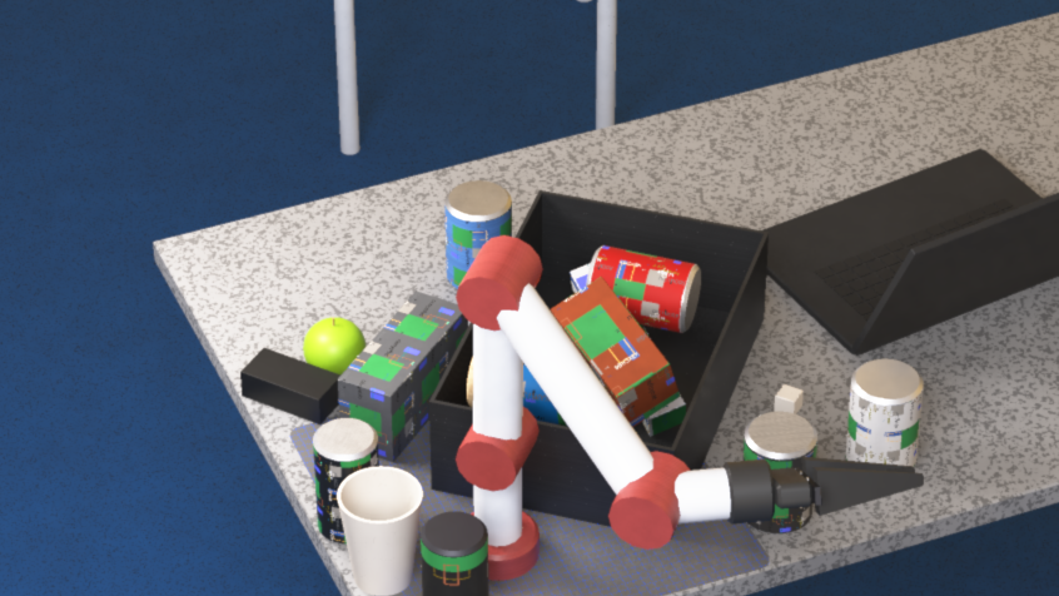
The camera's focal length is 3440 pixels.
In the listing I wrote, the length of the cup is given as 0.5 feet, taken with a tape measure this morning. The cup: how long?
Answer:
0.5 feet.
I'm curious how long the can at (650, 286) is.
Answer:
0.5 feet.
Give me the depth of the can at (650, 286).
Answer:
14.2 feet.
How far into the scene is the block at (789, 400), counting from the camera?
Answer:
14.4 feet.
